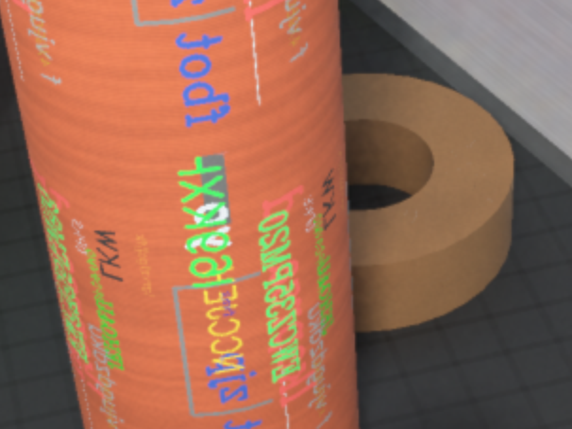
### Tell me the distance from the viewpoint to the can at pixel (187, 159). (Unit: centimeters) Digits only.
27.2

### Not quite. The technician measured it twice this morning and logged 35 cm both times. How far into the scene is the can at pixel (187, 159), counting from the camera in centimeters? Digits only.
35

